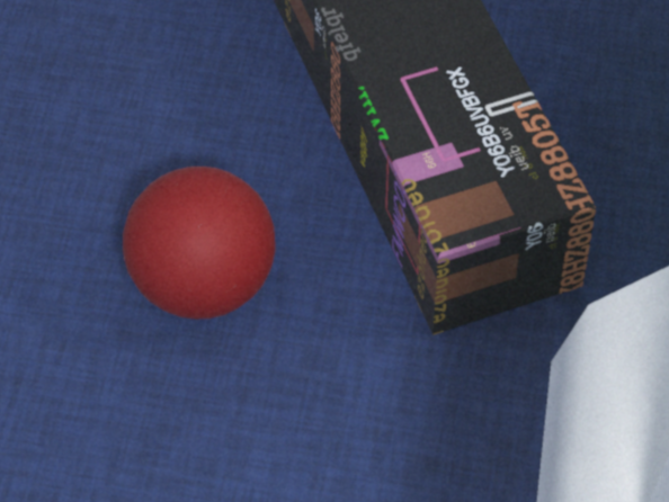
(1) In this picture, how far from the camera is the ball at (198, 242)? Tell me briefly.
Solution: Around 53.3 cm.
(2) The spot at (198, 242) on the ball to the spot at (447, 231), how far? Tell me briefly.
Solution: ~6.3 cm
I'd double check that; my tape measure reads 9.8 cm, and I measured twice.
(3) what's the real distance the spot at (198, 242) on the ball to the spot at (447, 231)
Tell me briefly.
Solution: 9.8 cm
